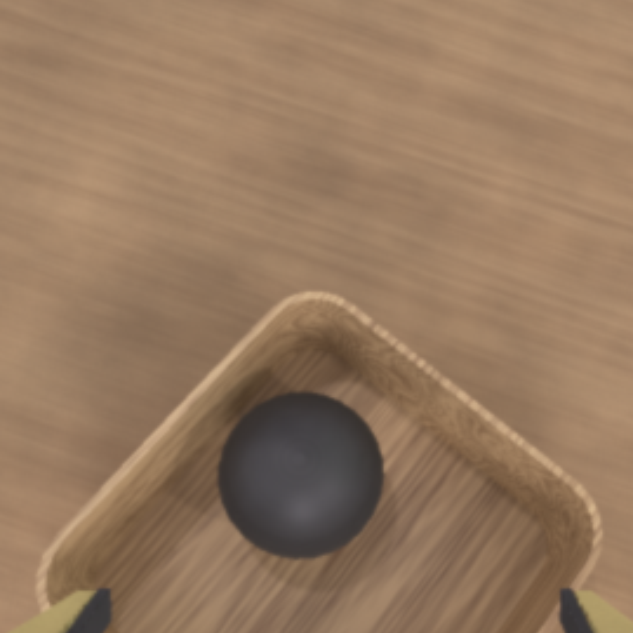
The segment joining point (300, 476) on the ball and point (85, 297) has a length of 143 mm.
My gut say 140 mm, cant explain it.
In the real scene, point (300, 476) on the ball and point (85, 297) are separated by 143 mm, point to point.
